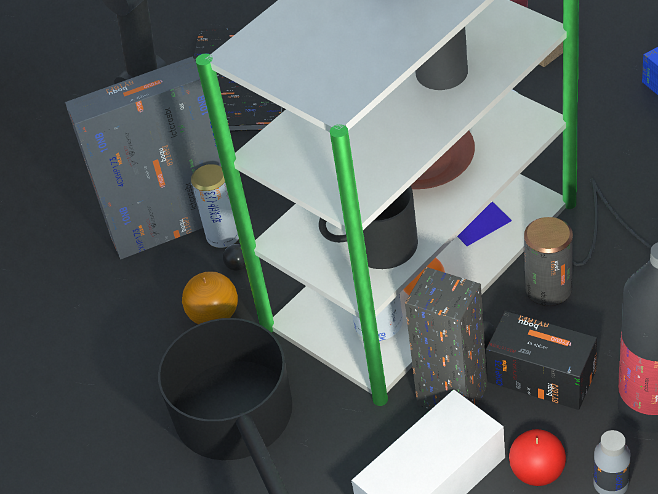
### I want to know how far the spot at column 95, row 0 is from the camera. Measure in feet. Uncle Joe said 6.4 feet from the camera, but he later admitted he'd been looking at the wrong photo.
8.7 feet

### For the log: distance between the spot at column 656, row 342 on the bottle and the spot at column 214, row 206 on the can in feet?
2.3 feet

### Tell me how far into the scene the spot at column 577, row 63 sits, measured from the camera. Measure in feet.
6.5 feet

